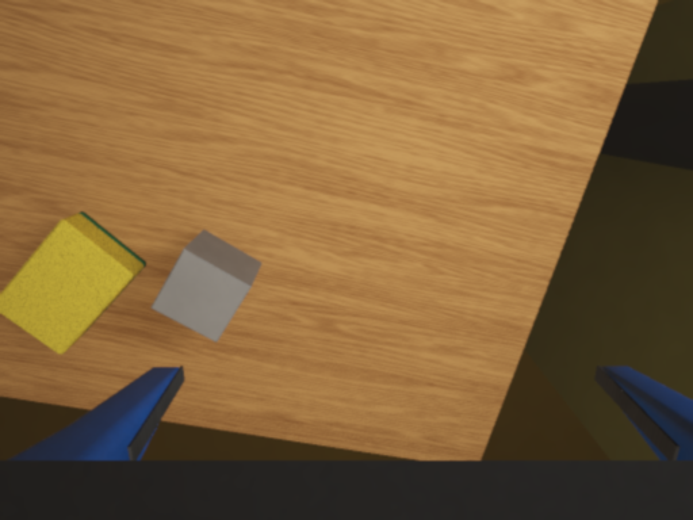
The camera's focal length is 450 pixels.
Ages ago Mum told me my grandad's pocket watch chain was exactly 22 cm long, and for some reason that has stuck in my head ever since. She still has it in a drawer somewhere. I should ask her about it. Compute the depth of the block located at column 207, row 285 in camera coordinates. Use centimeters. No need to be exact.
35 cm
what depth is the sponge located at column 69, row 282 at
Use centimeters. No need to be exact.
38 cm
